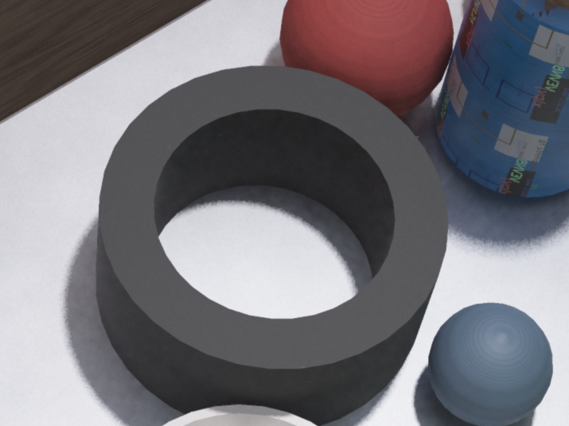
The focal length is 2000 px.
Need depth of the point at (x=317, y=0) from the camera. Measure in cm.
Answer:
66.7 cm.
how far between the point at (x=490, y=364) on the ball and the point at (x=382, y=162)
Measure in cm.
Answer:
7.4 cm.
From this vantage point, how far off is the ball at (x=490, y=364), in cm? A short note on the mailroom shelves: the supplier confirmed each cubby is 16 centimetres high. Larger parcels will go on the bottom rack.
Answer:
61.9 cm.
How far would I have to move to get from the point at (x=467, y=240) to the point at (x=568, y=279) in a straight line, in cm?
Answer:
3.7 cm.
